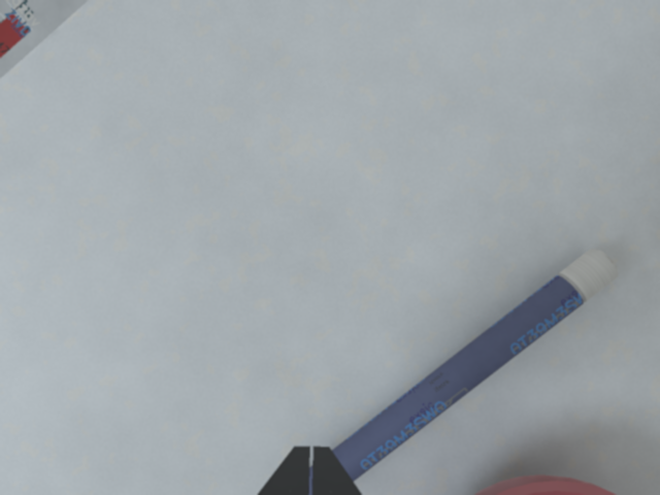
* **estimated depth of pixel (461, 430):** 17.2 centimeters
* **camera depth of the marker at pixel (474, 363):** 15.9 centimeters
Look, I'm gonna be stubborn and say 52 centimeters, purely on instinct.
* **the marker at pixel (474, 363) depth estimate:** 15.9 centimeters
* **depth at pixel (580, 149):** 16.5 centimeters
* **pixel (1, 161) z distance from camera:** 16.1 centimeters
